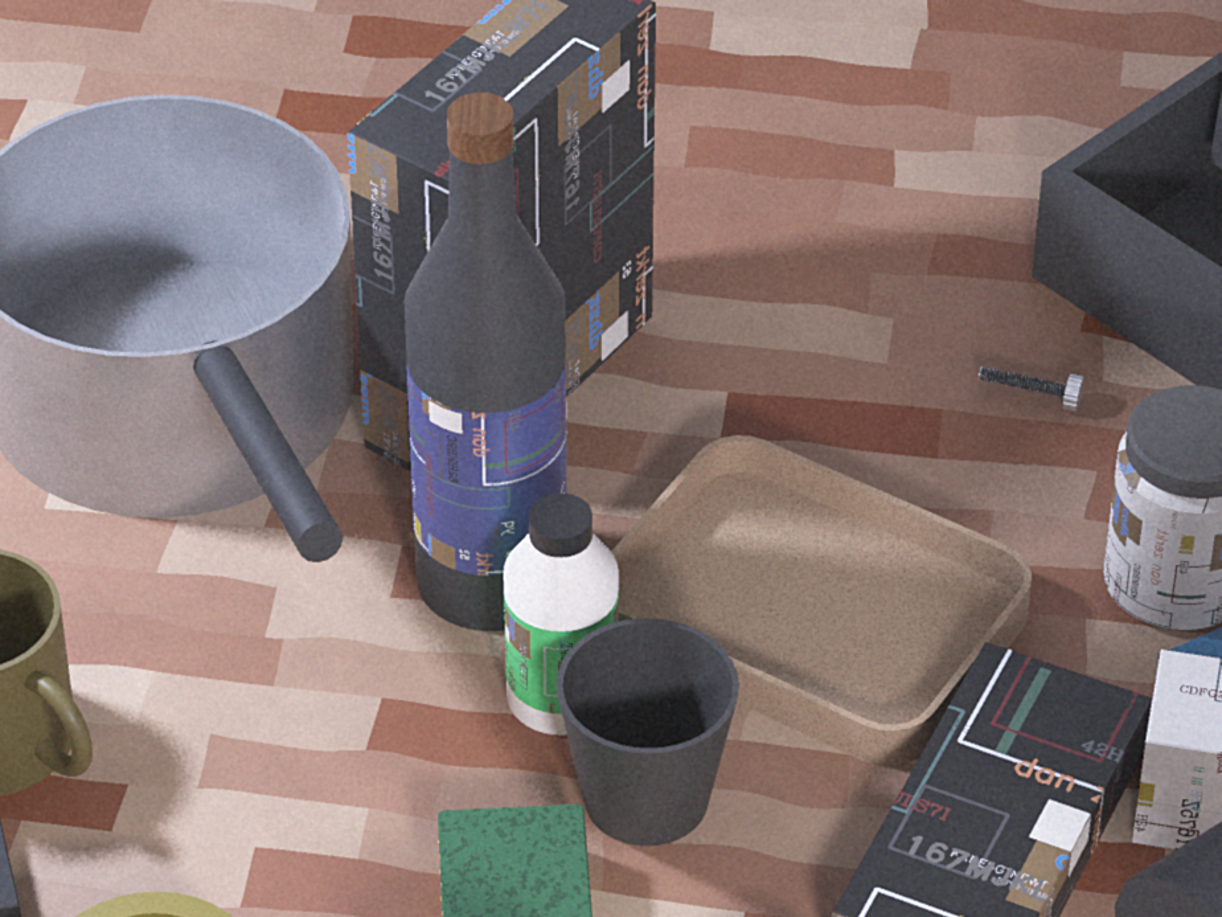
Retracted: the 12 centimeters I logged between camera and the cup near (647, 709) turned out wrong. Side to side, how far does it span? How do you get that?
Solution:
Depth ≈ 196.9 cm
Edges: (560, 707), (722, 752)
Size in pixels = √((722 - 560)² + (752 - 707)²) = 168 px
Focal length ≈ 4260 px
Real size = depth · size in pixels / focal length = 196.9 · 168 / 4260 = 7.8 cm
